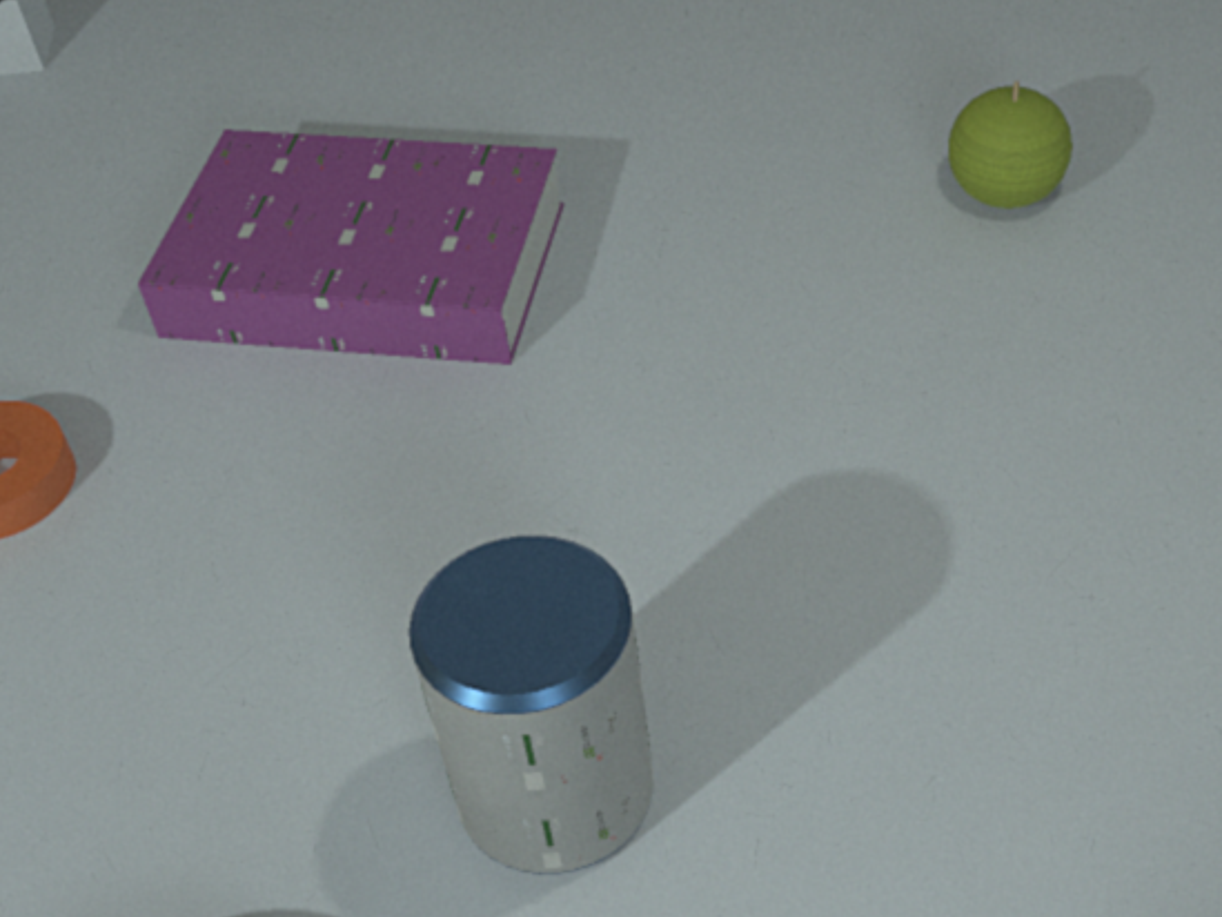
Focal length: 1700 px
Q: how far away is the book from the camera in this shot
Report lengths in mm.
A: 805
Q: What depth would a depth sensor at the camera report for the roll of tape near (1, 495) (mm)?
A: 729
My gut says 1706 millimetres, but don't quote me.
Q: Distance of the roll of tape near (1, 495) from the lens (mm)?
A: 729
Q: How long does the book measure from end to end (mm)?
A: 182
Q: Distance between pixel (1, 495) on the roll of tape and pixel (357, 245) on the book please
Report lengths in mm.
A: 197
